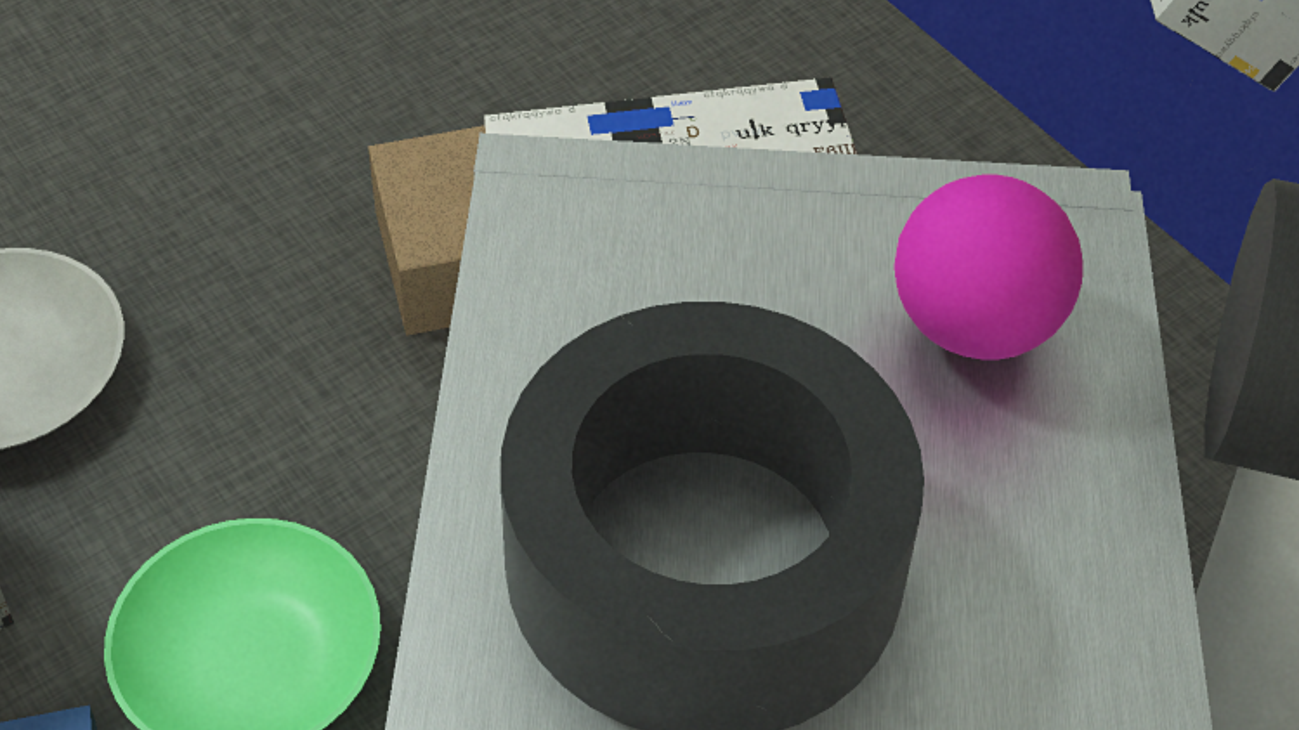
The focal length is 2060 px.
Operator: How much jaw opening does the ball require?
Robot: 5.6 centimetres
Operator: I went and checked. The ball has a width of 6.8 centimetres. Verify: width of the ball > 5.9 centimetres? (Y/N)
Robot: Y
